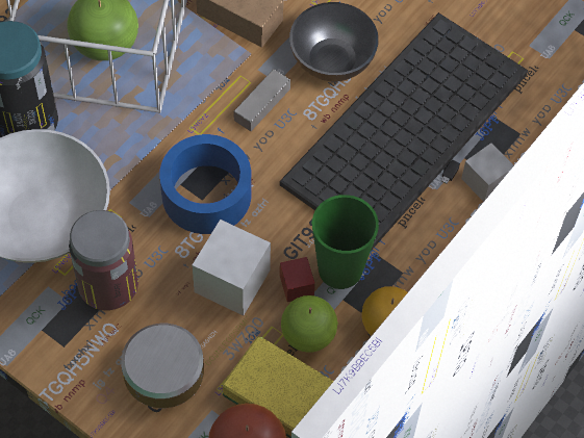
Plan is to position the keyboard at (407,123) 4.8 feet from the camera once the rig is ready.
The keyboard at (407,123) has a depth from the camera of 5.8 feet.
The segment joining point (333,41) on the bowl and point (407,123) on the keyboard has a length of 0.5 feet.
